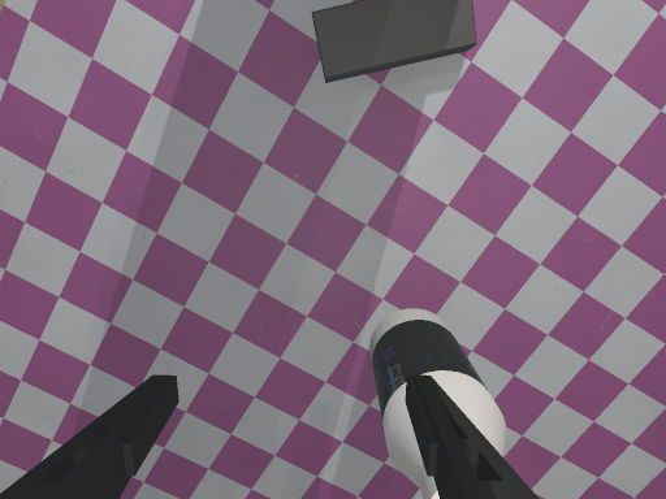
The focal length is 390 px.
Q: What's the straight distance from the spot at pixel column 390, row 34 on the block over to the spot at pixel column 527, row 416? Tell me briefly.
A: About 23 cm apart.
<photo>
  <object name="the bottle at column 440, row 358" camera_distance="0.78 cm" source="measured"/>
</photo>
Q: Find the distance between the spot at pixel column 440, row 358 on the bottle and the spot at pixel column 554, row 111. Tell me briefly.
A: Roughly 13 cm in a straight line.
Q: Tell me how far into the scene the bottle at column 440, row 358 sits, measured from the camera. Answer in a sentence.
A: Roughly 17 cm. The 0.78 cm figure must have the wrong number or unit.
